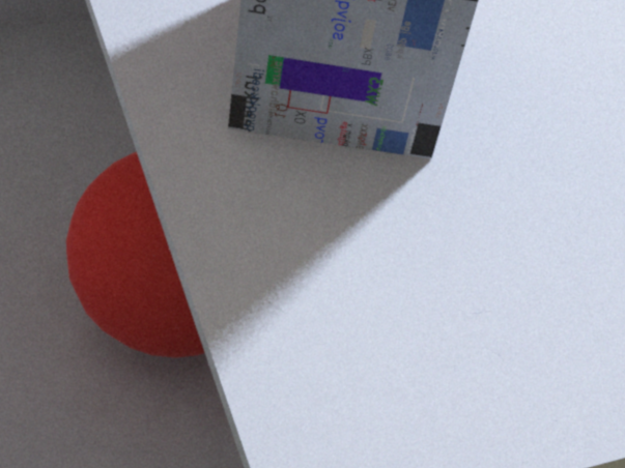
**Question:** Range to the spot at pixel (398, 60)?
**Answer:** Maybe 35.5 centimeters.

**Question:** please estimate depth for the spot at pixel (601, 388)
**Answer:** I'd say 33.2 centimeters.

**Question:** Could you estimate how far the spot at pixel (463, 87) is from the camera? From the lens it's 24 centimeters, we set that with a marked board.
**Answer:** The answer is 24 centimeters.

